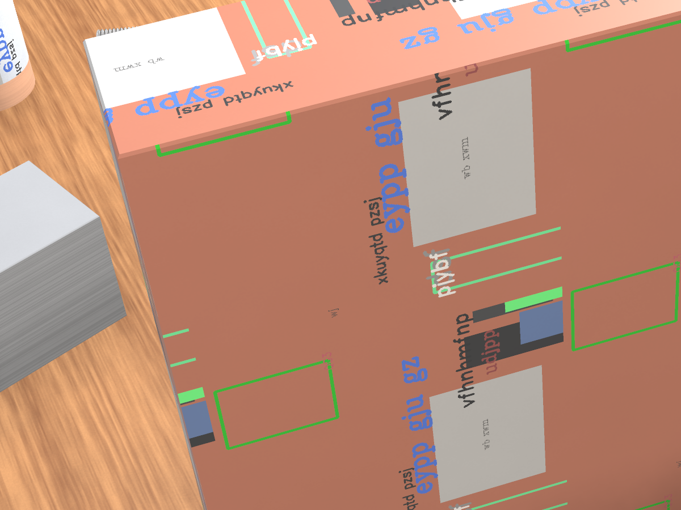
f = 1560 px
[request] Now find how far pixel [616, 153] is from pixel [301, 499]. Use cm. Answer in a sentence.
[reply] The distance from pixel [301, 499] to pixel [616, 153] is 15.2 cm.
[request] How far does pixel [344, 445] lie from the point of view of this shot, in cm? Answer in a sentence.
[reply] The distance between the lens and pixel [344, 445] is 49.2 cm.
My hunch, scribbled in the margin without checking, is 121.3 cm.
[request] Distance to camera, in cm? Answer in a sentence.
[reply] The scene depth at pixel [344, 445] is 49.2 cm.
